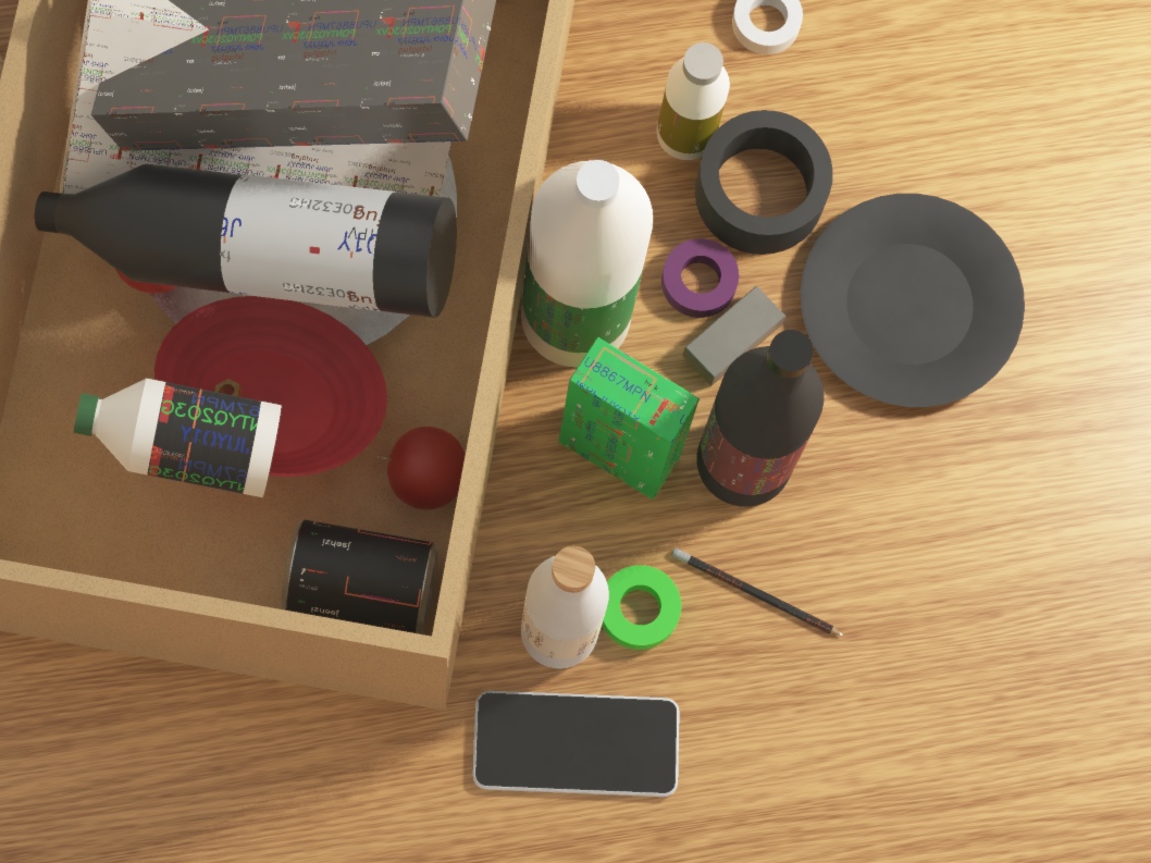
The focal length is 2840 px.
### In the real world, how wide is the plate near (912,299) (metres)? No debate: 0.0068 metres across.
0.0068 metres can't be right. It looks like about 0.18 metres.

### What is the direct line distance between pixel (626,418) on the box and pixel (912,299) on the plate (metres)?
0.33 metres

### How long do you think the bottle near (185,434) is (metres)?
0.14 metres

